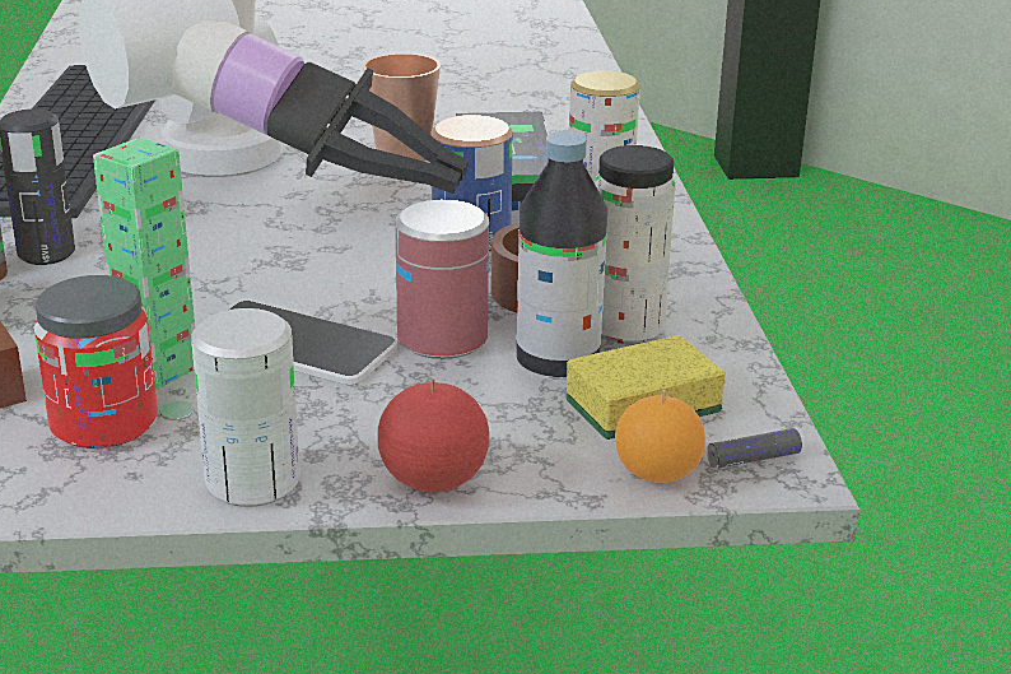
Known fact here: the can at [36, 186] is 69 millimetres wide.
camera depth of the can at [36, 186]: 1761 millimetres
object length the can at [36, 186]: 189 millimetres
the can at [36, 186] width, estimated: 69 millimetres
